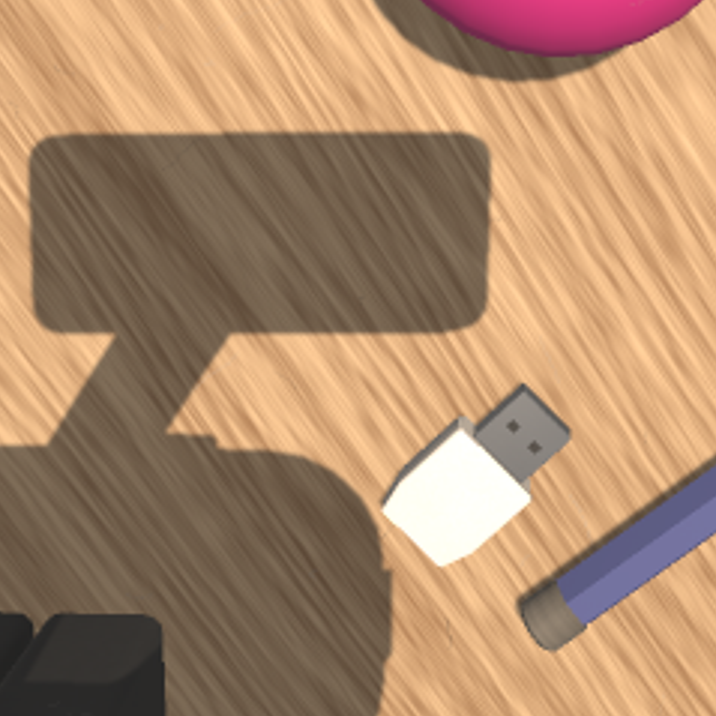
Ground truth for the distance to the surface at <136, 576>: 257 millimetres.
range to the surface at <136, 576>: 257 millimetres
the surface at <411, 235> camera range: 228 millimetres
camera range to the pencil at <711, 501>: 226 millimetres
